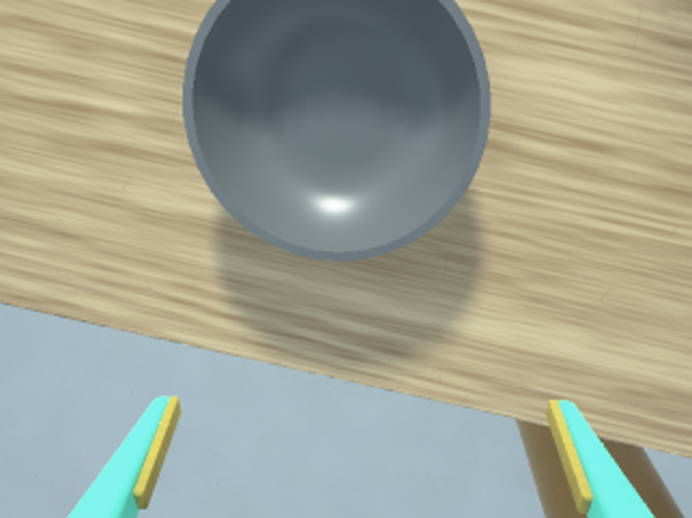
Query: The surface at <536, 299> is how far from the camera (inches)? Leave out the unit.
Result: 8.8
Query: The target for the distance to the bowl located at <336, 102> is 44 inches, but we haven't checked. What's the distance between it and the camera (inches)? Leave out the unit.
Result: 8
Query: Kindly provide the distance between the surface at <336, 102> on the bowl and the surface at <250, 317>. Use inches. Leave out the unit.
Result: 3.4
